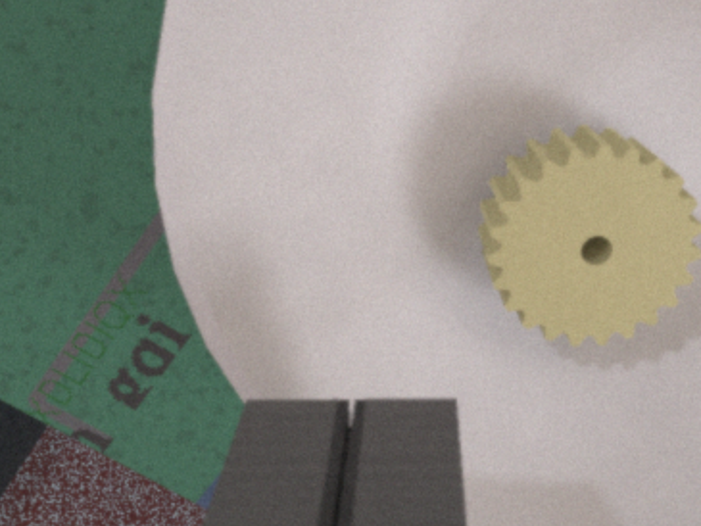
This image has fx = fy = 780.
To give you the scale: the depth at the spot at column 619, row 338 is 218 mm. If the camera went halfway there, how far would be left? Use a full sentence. Going by the figure you gave, it's 109 mm.
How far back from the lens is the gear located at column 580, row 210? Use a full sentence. Relative to the camera, the gear located at column 580, row 210 sits at a depth of 186 mm.
